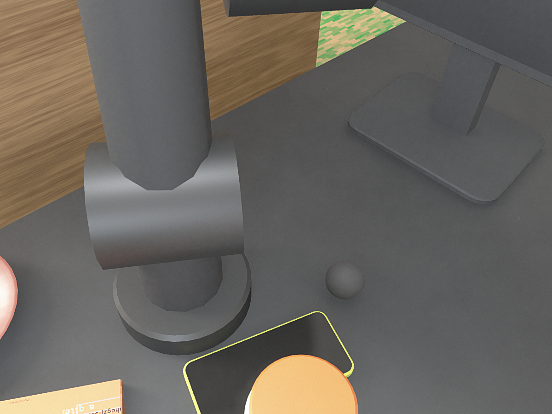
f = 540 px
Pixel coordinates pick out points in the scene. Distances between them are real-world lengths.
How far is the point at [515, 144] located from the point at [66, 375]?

It comes to 58.9cm.

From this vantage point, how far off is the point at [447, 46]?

Approximately 86.2cm.

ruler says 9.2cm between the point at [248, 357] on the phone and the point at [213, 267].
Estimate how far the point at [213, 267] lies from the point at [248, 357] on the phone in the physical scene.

No need to estimate: it's 9.2cm.

